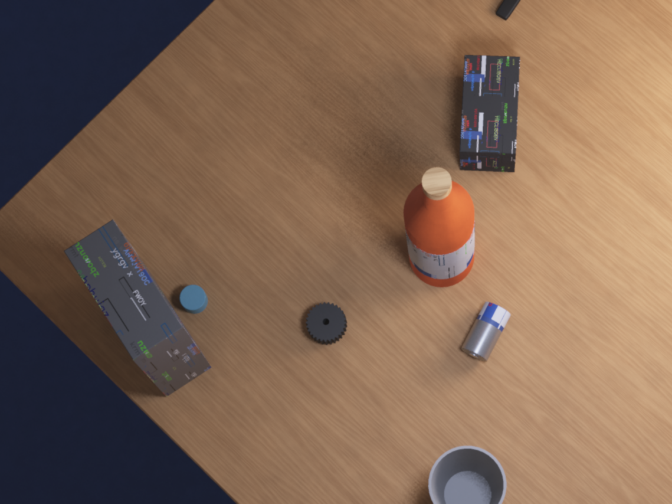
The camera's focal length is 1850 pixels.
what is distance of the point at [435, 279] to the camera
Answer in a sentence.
The range from the camera to the point at [435, 279] is 2.12 meters.

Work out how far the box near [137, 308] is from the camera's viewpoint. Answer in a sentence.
Along the camera's viewing axis, the box near [137, 308] is 1.94 meters out.

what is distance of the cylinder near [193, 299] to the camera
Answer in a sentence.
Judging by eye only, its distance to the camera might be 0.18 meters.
The distance from the camera to the cylinder near [193, 299] is 2.15 meters.

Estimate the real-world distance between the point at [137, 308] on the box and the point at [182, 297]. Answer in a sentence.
The distance from the point at [137, 308] on the box to the point at [182, 297] is 0.21 meters.

